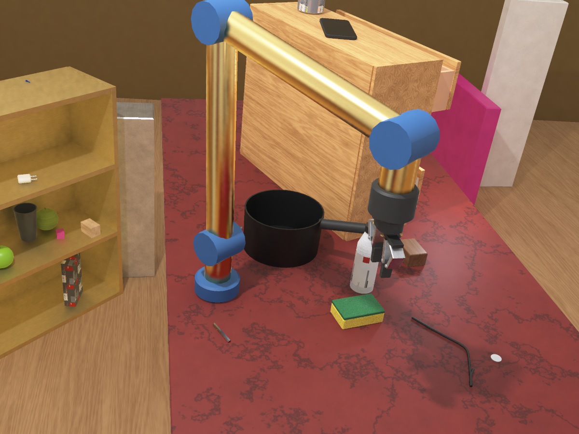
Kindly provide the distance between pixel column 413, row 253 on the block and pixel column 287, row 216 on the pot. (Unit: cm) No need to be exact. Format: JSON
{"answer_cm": 30}
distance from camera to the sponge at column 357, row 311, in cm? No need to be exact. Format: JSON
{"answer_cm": 122}
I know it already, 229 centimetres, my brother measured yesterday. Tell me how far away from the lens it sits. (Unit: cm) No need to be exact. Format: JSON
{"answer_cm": 229}
